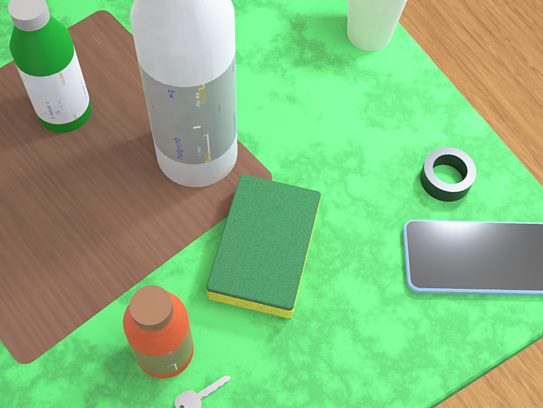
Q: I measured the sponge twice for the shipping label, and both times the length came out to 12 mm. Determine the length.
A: I think there's been a mix-up: it looks like 11.6 cm, not 12 mm.
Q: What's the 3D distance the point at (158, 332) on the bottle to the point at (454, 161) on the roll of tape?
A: 32.9 cm
